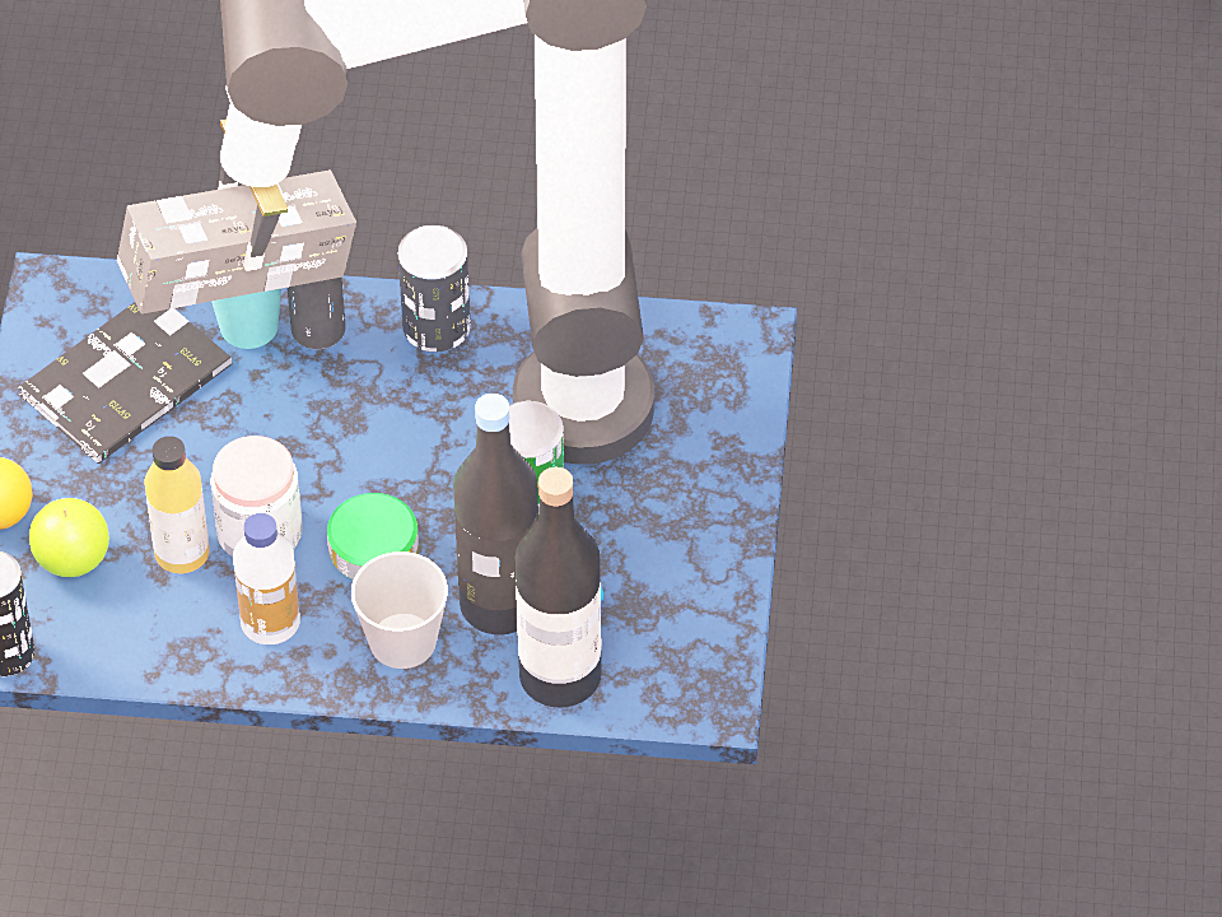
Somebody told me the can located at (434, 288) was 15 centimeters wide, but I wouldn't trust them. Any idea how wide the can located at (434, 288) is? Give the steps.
Depth ≈ 462.0 cm
Opposite edges: (399, 290), (467, 287)
Span in pixels = √((467 − 399)² + (290 − 287)²) = 68 px
Focal length ≈ 4830 px
True span = depth × span in pixels ÷ focal length = 462.0 × 68 ÷ 4830 = 6.5 cm
